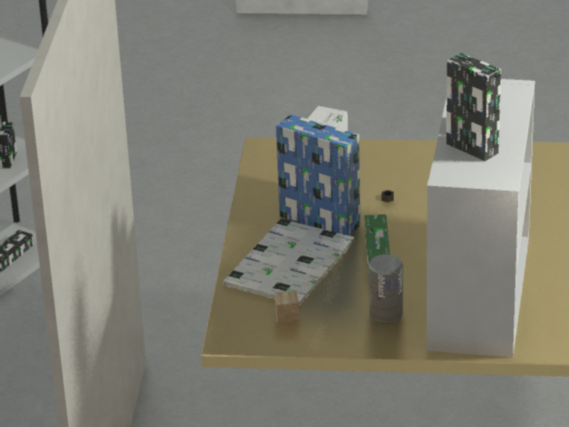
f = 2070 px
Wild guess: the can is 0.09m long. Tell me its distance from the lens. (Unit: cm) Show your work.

True span ~ 13.3 cm
Edge pixels: (385, 254), (385, 323)
Span in pixels = 323 - 254 = 69 px
Depth = focal length * true span / span in pixels = 2070 * 13.3 / 69 = 399.0 cm
